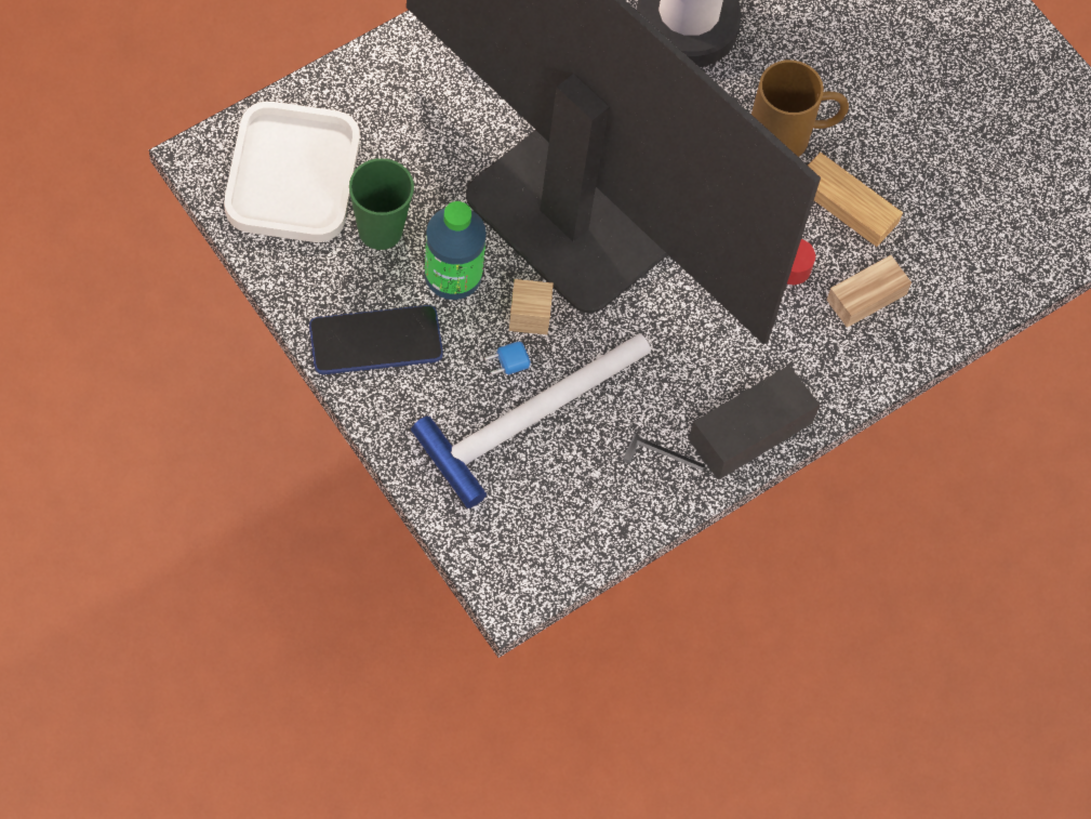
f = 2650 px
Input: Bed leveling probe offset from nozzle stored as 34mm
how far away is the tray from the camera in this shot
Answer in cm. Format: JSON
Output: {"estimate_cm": 307}
